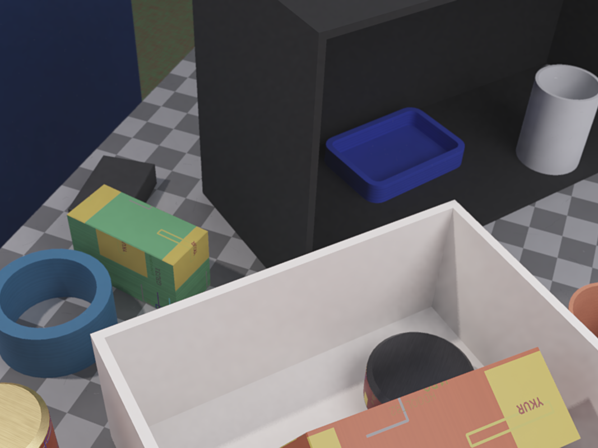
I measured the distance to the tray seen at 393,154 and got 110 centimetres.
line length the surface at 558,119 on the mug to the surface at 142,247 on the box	53.8 centimetres
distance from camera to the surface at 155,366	73.7 centimetres
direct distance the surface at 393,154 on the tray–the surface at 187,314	47.6 centimetres
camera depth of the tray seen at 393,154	110 centimetres
